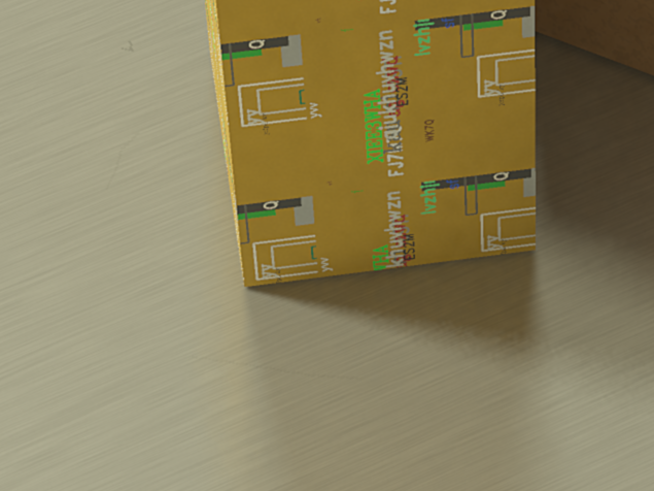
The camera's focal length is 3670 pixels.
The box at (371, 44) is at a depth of 31 inches.
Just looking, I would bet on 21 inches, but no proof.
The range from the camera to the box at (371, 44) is 31 inches.
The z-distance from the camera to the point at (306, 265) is 33 inches.
